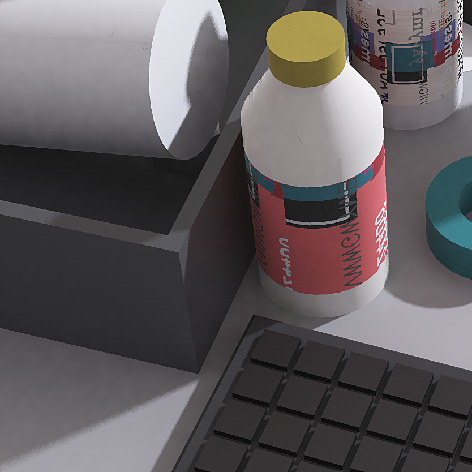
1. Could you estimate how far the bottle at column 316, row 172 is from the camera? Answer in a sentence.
It's about 27.8in away.
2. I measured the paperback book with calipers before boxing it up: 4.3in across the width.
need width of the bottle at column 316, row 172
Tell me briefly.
roughly 2.2in
